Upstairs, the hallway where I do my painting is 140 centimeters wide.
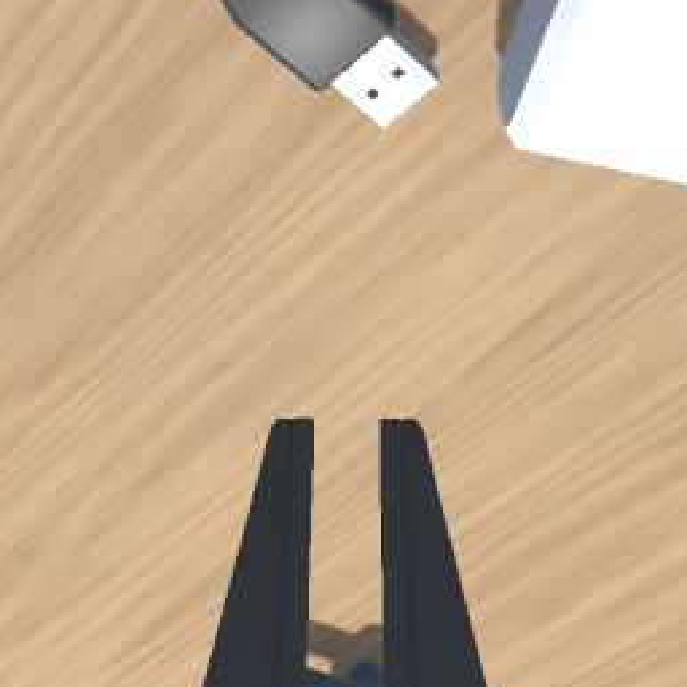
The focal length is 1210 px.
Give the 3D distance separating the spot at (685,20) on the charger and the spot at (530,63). ~2.2 centimeters
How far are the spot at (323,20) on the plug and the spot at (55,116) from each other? ~5 centimeters
